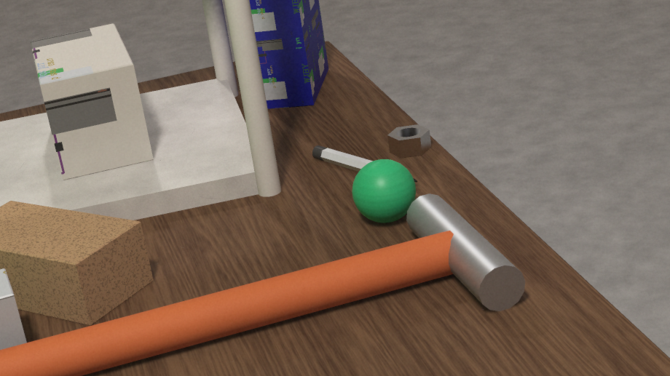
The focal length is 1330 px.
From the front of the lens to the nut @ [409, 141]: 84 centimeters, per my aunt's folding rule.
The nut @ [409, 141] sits 84 centimeters from the camera.
